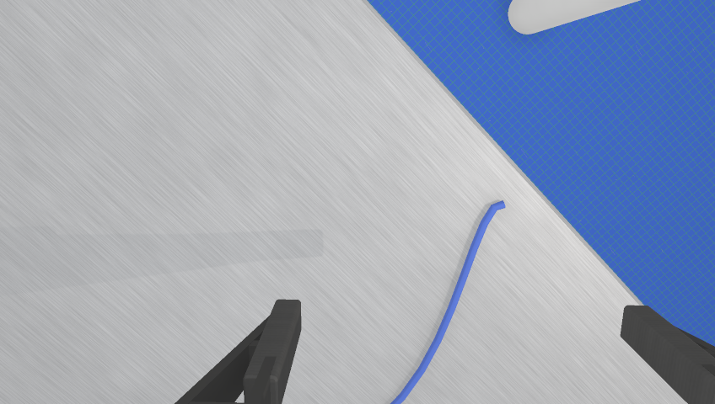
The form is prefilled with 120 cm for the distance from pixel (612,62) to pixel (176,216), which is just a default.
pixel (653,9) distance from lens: 110 cm
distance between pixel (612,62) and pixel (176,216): 114 cm
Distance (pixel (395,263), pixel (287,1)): 13 cm
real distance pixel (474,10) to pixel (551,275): 98 cm
